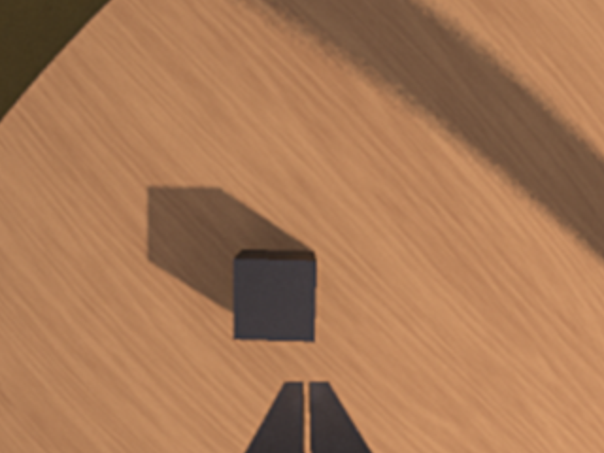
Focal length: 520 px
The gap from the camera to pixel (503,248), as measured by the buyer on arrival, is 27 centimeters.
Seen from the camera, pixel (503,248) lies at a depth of 27 centimeters.
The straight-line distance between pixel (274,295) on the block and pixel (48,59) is 80 centimeters.
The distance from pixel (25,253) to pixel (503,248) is 27 centimeters.
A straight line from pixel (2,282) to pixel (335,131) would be 21 centimeters long.
